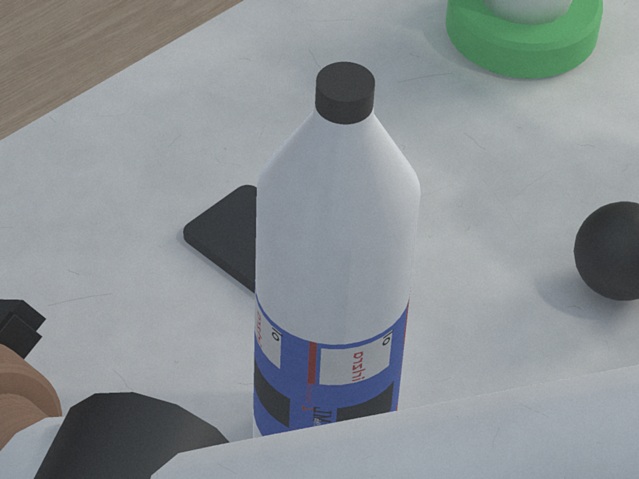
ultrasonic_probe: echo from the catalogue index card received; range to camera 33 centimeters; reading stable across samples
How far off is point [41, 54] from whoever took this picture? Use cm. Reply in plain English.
The depth of point [41, 54] is 261.3 centimeters.

